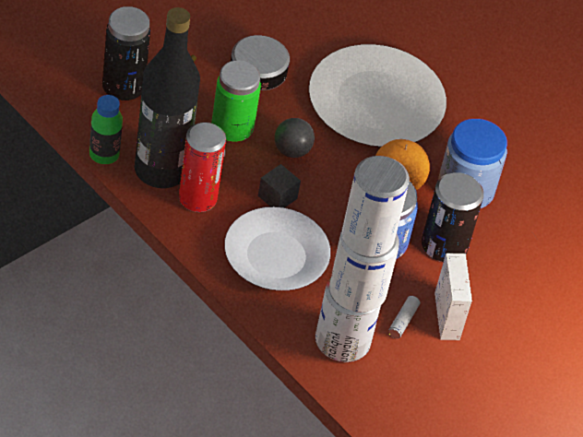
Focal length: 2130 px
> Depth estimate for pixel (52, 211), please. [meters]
~3.87 m
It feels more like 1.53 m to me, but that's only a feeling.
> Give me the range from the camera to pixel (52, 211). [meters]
~3.87 m
